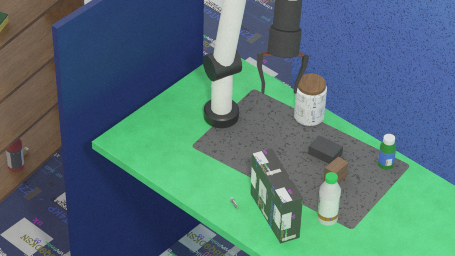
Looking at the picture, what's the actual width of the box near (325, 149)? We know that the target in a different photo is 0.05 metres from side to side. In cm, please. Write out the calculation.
Distance from the camera ≈ 385.2 cm
Edges: (321, 159), (330, 140)
Size in pixels = √((330 − 321)² + (159 − 140)²) = 21 px
Focal length ≈ 1440 px
Physical size = distance from the camera × size in pixels / focal length = 385.2 × 21 / 1440 = 5.6 cm
